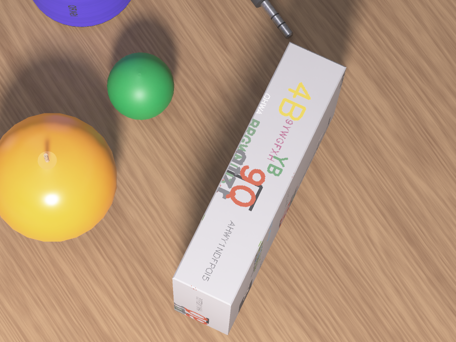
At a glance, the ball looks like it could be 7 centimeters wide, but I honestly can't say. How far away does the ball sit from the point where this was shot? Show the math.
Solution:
Real size: about 4.2 cm
Edge pixels: (116, 62), (163, 109)
Apparent size = sqrt((163 - 116)^2 + (109 - 62)^2) = 66 px
Focal length: about 1580 px
Depth = focal length * real size / apparent size = 1580 * 4.2 / 66 = 100.5 cm
